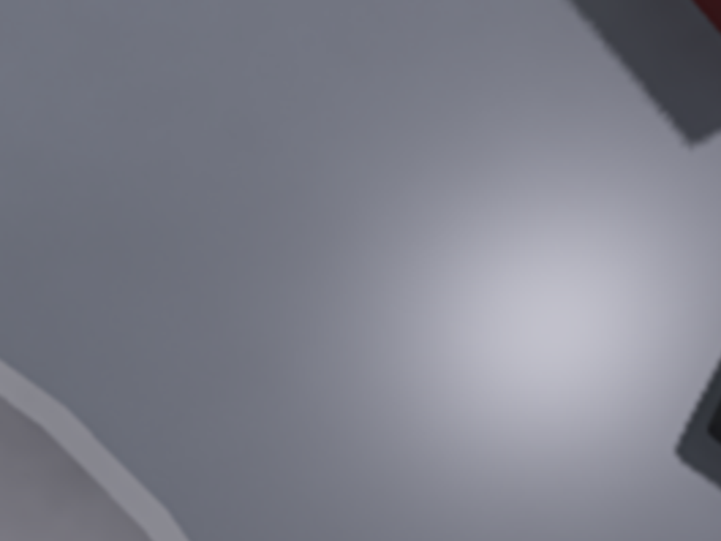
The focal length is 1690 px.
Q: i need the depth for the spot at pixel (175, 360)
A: 0.241 m.
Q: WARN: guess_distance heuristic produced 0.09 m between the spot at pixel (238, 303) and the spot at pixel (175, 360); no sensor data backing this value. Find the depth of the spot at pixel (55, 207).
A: 0.242 m.
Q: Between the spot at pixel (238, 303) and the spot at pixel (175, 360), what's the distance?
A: 0.013 m.
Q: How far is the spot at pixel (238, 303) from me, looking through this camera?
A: 0.246 m.
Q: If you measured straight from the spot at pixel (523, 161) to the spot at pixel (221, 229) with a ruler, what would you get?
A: 0.05 m.
